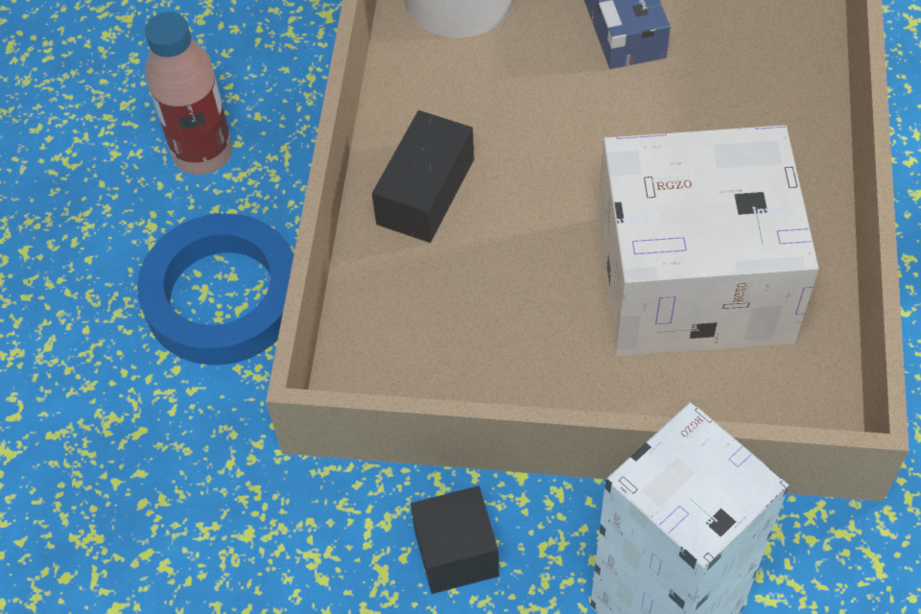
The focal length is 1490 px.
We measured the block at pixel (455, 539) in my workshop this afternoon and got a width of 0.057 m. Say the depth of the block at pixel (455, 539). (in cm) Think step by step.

Real span ≈ 5.7 cm (as stated)
Endpoints: (420, 548), (492, 529)
Apparent span = √((492 − 420)² + (548 − 529)²) = 74 px
Distance from the camera = focal length × real span / apparent span = 1490 × 5.7 / 74 = 114.8 cm
